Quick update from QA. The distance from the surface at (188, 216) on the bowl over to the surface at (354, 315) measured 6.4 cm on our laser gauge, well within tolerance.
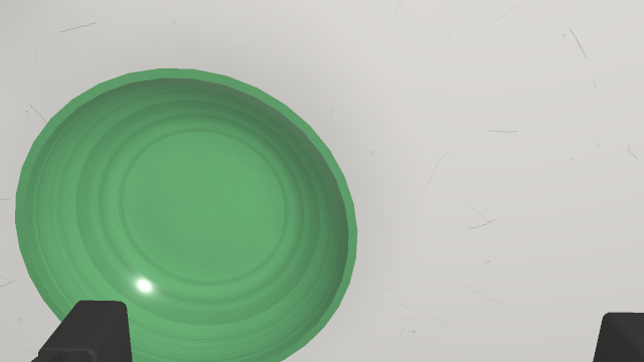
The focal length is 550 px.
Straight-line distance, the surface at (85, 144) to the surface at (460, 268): 12 cm.
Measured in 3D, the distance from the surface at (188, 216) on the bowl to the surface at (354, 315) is 6.4 cm.
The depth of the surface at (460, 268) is 17.8 cm.
